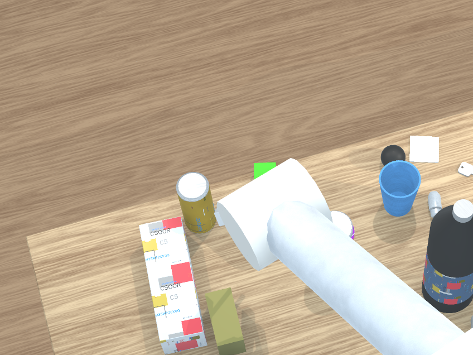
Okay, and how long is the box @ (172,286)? My estimate is 0.22m.
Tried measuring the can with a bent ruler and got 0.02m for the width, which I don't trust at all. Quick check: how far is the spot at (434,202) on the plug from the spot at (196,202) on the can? Estimated: 0.41m.
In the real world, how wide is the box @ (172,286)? roughly 0.07m
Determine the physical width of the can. The can: about 0.05m.
